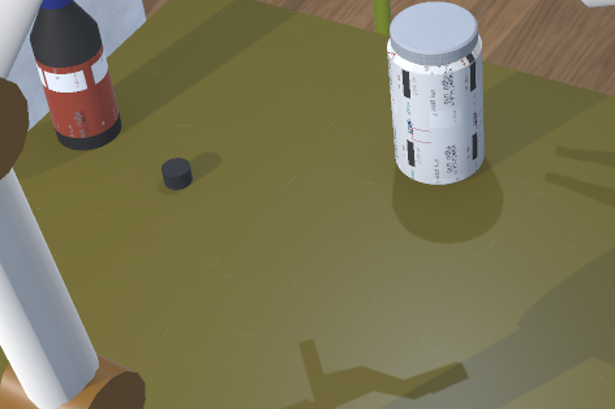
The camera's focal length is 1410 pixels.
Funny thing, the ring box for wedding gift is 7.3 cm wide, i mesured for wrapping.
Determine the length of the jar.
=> 15.8 cm.
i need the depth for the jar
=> 115.1 cm.
